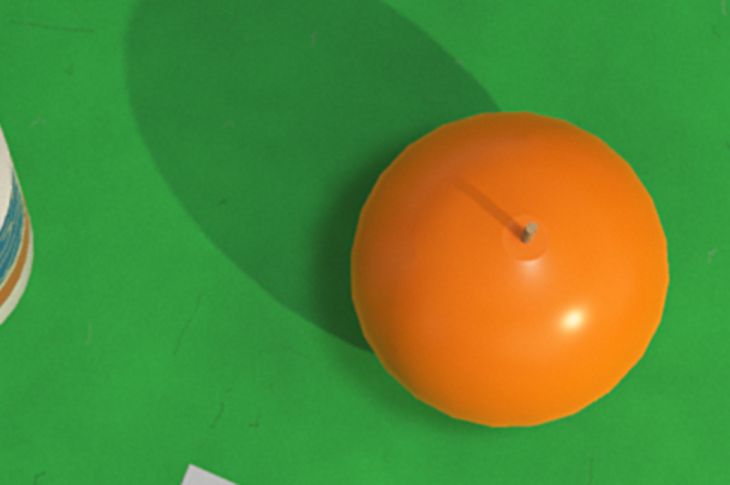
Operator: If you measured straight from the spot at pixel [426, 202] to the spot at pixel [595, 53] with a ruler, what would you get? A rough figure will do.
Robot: 9 cm.
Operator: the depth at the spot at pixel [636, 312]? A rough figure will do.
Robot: 55 cm.
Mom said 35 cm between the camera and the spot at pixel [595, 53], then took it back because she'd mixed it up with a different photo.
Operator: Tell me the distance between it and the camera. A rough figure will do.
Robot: 62 cm.
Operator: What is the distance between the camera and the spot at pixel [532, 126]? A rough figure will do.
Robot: 56 cm.
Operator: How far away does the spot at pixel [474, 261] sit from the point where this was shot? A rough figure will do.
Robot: 54 cm.
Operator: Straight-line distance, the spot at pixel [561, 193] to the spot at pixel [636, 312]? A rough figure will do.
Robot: 3 cm.
